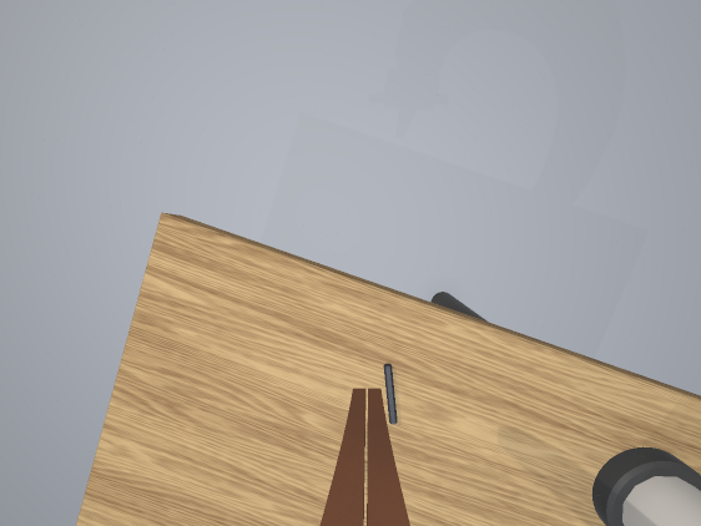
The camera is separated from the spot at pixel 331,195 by 112.1 centimeters.
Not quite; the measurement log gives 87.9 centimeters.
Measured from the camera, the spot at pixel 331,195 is 87.9 centimeters away.
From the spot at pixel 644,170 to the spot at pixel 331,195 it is 89.4 centimeters.
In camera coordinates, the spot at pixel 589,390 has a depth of 19.5 centimeters.
